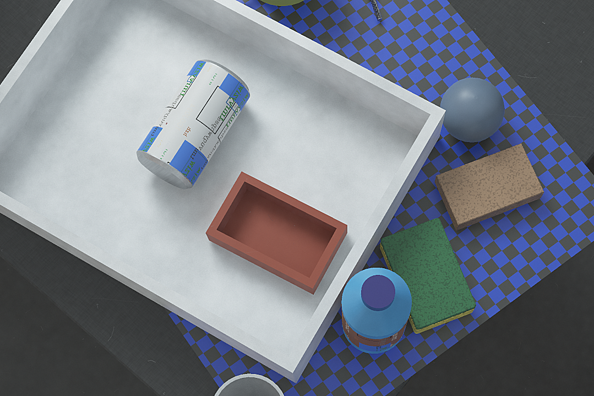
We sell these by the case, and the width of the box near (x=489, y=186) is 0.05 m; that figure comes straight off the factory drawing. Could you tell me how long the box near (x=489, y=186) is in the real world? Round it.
It's 0.08 m long.
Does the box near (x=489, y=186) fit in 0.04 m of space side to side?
no
